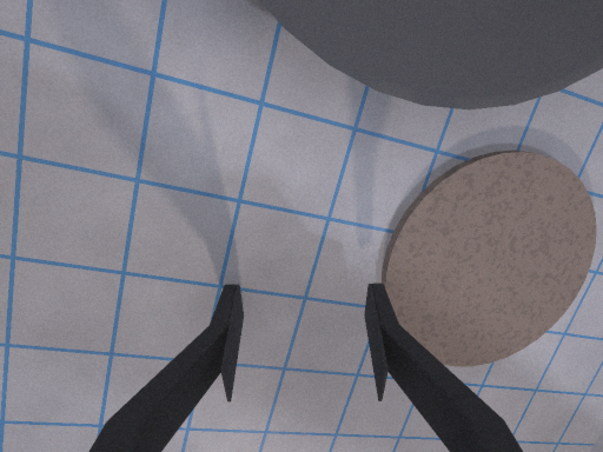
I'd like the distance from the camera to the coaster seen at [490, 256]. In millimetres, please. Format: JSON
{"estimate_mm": 149}

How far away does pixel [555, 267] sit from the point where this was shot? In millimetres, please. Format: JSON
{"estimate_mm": 158}

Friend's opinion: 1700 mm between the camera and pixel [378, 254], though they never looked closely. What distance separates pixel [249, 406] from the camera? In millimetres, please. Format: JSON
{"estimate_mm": 154}

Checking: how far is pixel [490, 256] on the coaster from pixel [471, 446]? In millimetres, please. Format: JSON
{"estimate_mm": 79}

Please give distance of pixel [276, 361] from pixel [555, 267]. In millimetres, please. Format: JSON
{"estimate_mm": 116}

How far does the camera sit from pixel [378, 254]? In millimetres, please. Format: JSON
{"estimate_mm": 144}

